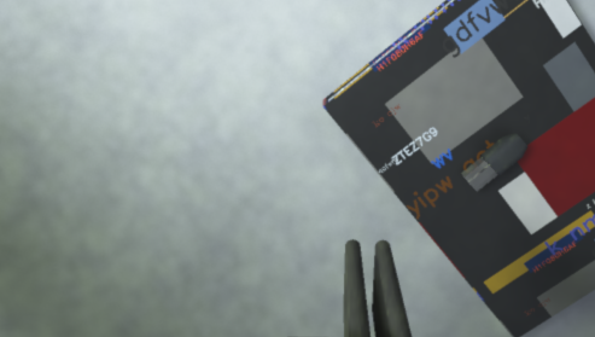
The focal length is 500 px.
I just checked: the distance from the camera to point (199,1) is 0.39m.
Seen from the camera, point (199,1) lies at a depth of 0.39m.
